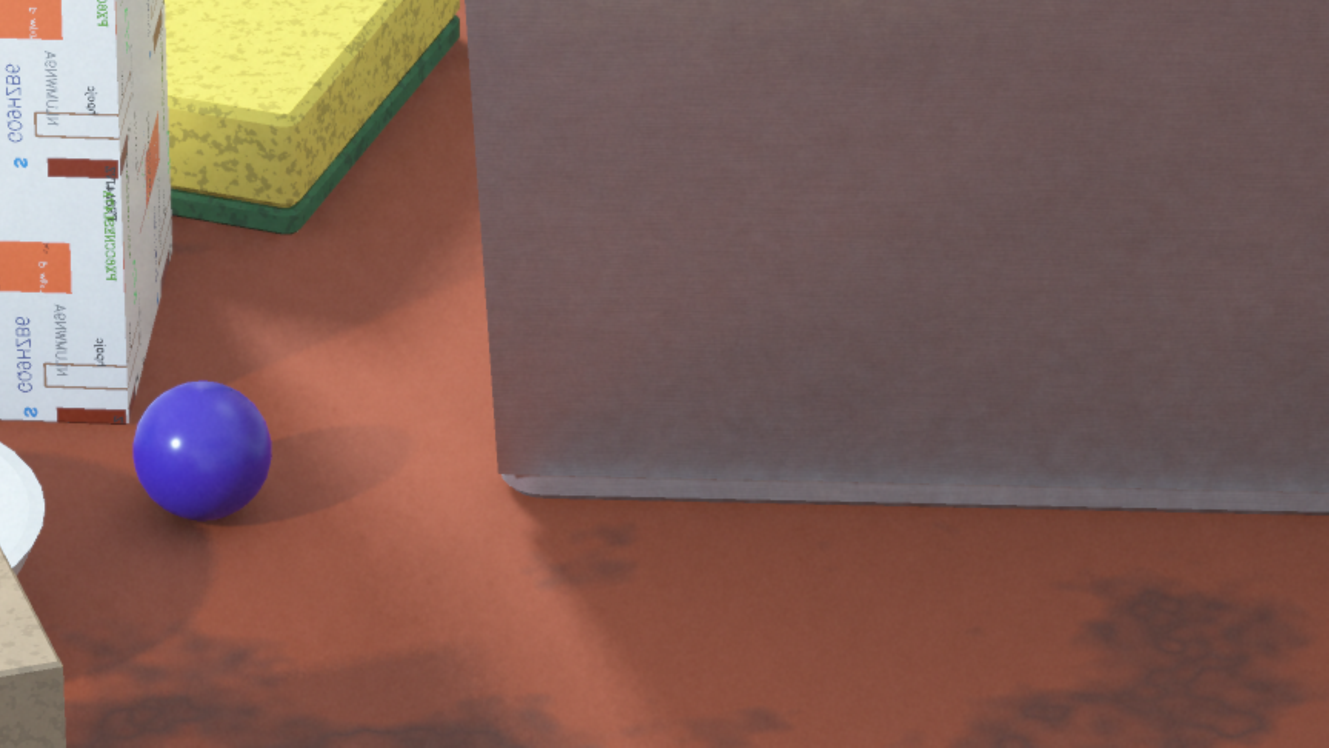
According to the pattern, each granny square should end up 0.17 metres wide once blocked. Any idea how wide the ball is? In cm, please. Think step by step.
Distance from the camera ≈ 163.6 cm
Opposite edges: (134, 450), (271, 450)
Size in pixels = 271 − 134 = 137 px
Focal length ≈ 8270 px
True size = distance from the camera × size in pixels / focal length = 163.6 × 137 / 8270 = 2.7 cm
